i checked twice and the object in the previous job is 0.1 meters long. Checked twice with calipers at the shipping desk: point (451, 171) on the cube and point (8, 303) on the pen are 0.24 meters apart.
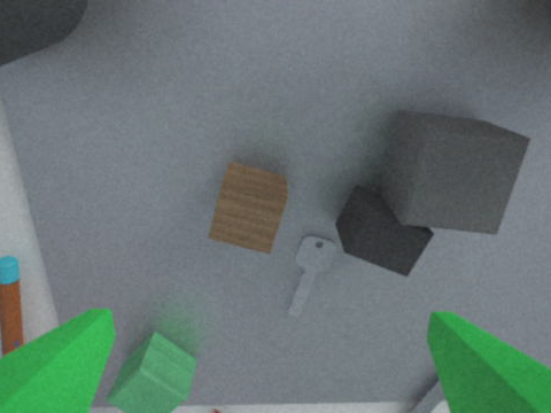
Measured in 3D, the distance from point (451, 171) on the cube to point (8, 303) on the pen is 0.24 meters.
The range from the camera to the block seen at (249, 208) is 0.19 meters.
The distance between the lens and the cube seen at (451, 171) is 0.17 meters.
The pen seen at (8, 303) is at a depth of 0.23 meters.
